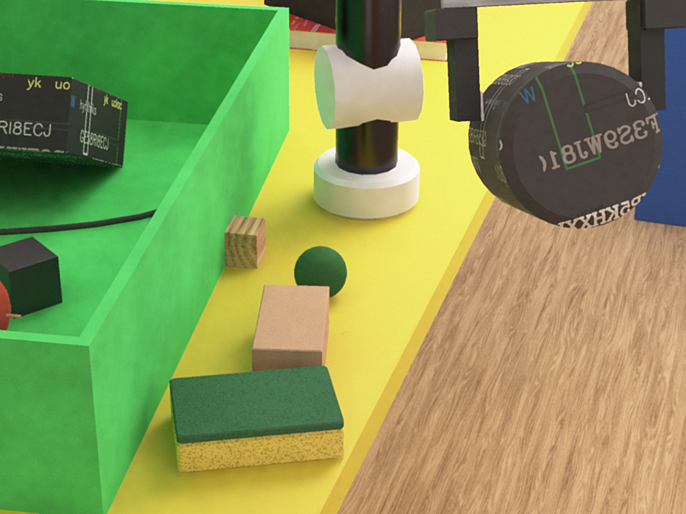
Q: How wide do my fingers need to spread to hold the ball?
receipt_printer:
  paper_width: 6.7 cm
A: About 3.9 cm.
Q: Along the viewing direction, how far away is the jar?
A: I'd estimate 76.3 cm.
